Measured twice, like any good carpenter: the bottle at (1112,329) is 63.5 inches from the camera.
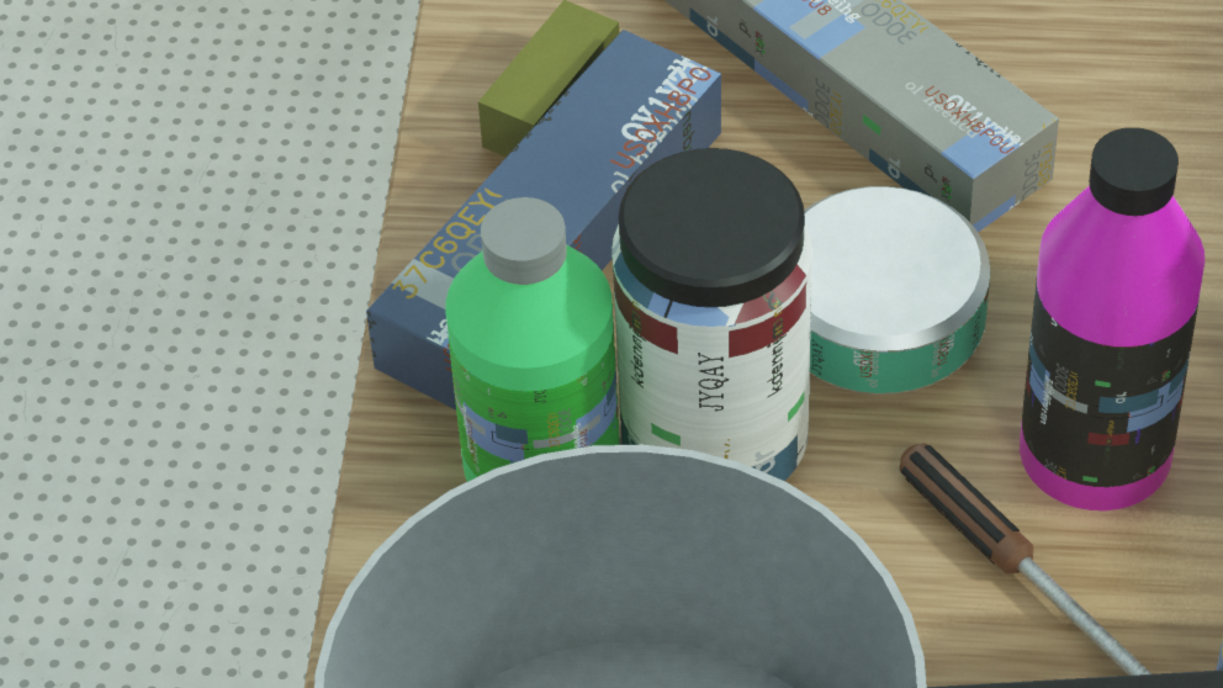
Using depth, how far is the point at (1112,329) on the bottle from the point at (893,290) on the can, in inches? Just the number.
7

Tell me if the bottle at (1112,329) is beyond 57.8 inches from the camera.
yep

